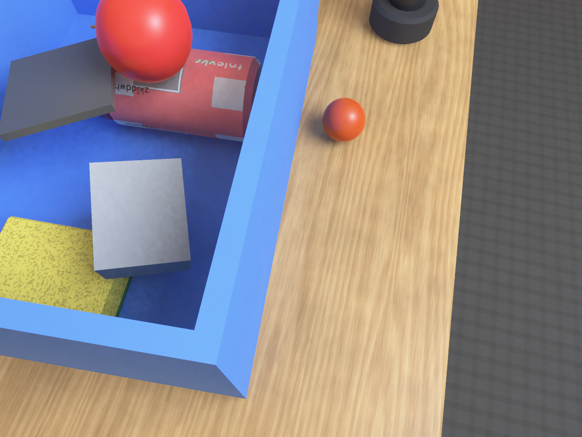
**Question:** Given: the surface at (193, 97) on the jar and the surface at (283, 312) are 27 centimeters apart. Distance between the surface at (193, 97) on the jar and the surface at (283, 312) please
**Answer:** 27 centimeters

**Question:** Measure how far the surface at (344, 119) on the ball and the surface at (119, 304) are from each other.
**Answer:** About 34.5 centimeters

